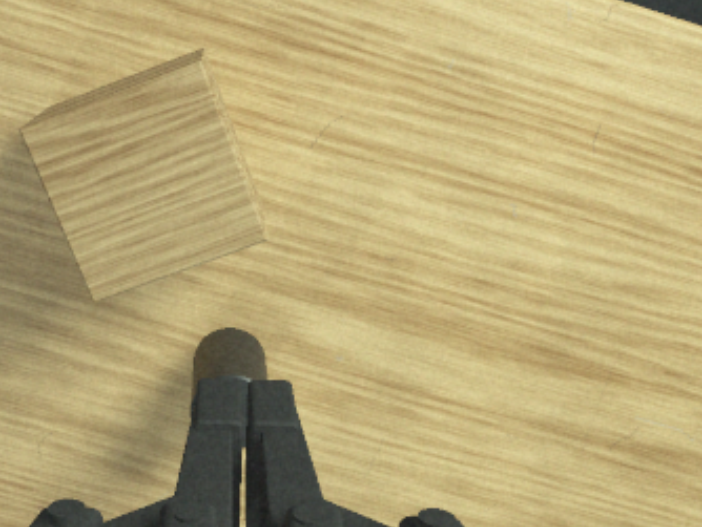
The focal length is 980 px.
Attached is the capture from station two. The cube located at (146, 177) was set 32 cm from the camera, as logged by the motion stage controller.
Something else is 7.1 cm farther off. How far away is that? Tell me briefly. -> That would be 39.1 cm.
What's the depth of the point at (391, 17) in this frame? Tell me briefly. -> 38 cm.
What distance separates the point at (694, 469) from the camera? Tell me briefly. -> That's 45.3 cm.
